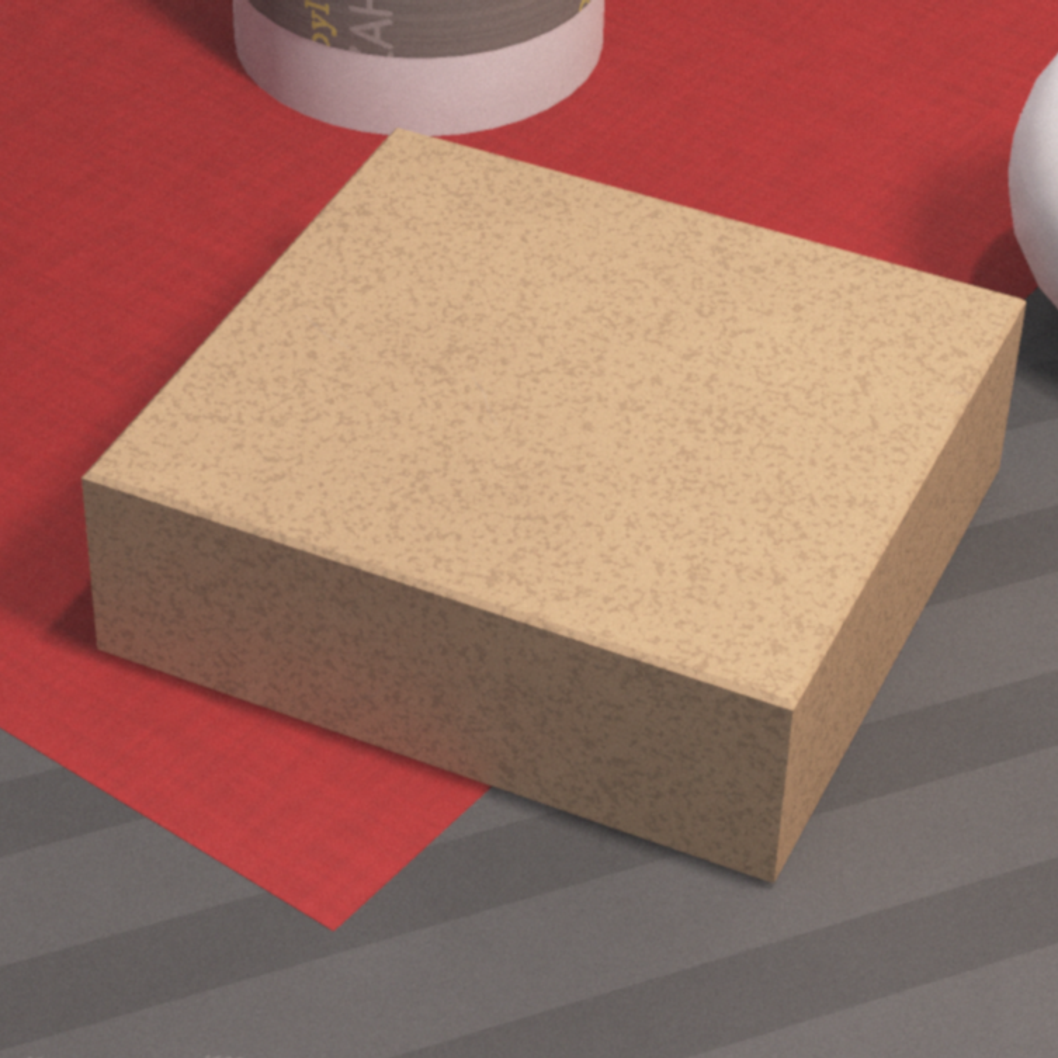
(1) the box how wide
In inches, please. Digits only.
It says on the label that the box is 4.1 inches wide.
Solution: 4.1
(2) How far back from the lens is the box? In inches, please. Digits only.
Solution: 15.4
